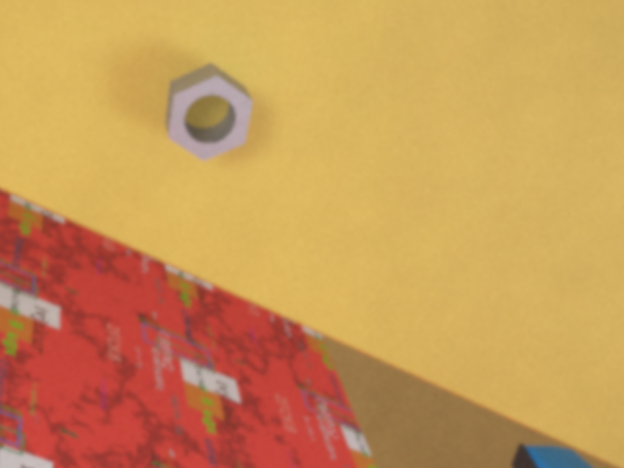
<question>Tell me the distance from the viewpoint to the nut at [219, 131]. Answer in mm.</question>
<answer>271 millimeters</answer>
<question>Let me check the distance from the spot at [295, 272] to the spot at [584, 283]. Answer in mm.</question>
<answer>117 millimeters</answer>
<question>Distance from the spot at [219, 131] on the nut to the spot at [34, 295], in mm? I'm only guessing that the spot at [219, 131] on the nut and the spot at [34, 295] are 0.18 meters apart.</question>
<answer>455 millimeters</answer>
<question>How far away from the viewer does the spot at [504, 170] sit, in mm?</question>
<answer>315 millimeters</answer>
